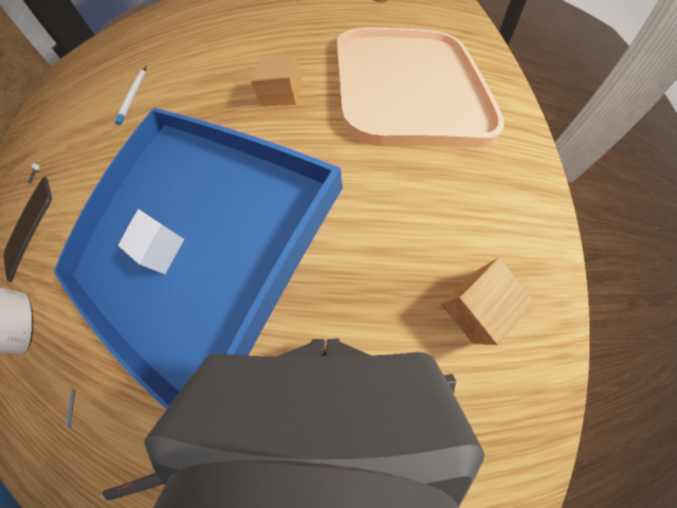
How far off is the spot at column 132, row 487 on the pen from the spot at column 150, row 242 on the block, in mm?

194 mm

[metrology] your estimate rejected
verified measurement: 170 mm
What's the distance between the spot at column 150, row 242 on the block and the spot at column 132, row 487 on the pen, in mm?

170 mm

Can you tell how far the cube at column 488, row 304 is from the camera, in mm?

111 mm

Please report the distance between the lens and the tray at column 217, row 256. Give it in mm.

152 mm

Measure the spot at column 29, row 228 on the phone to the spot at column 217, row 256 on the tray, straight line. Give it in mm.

280 mm

